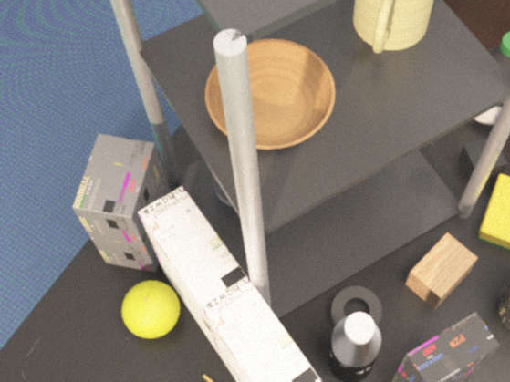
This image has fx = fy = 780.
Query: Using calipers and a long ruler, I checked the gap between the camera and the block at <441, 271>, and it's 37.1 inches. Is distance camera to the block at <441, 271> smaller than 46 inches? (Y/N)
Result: Y
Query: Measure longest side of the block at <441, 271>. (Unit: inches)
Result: approximately 3.2 inches
